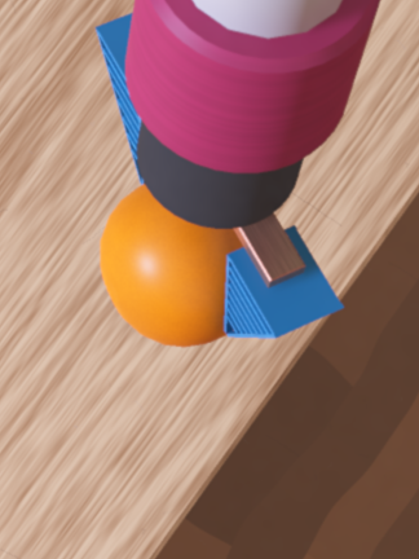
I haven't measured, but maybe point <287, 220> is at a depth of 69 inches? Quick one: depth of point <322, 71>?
approximately 26.4 inches
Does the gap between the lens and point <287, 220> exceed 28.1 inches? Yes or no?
yes
